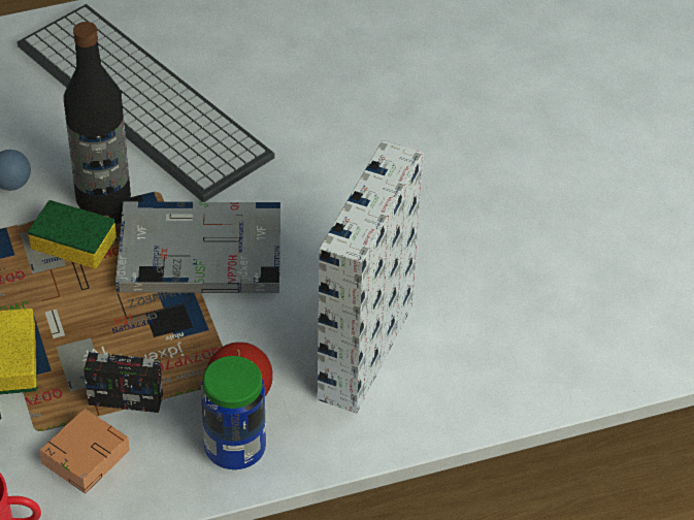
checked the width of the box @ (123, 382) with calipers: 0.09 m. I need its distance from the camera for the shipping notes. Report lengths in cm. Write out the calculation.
Physical span ≈ 9.0 cm (your figure)
Opposite edges: (85, 378), (161, 386)
Span in pixels = √((161 − 85)² + (386 − 378)²) = 76 px
Focal length ≈ 1830 px
Depth = focal length × physical span ÷ span in pixels = 1830 × 9.0 ÷ 76 = 216.7 cm
